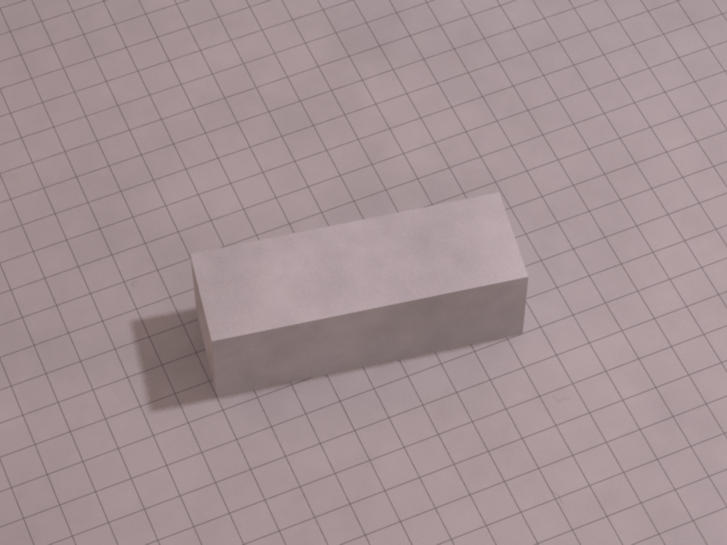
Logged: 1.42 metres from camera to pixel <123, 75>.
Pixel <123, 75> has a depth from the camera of 1.42 metres.
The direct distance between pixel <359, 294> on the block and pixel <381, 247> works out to 0.03 metres.
